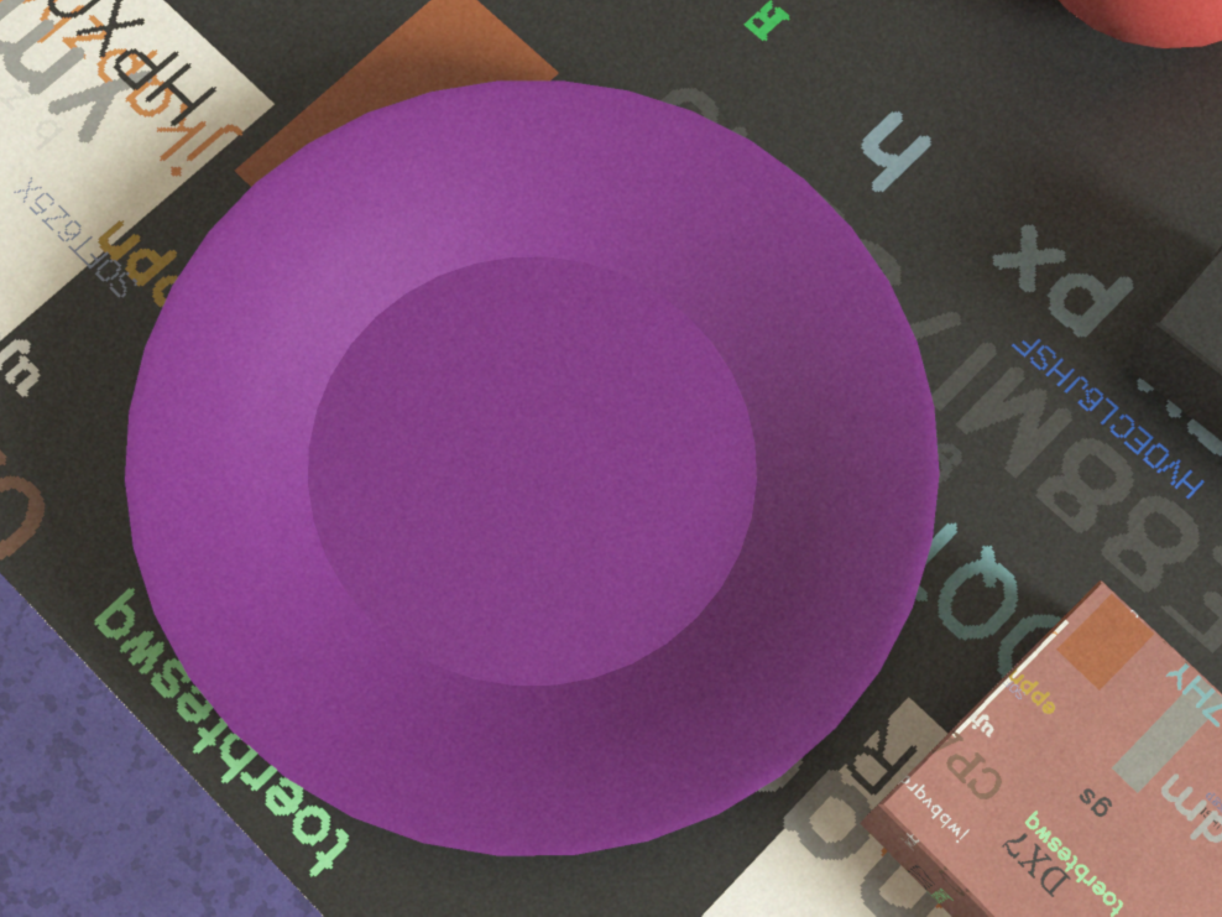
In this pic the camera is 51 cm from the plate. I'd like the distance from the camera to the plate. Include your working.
Distance from the camera ≈ 51.0 cm (from the question)
So the depth is 51.0 cm.
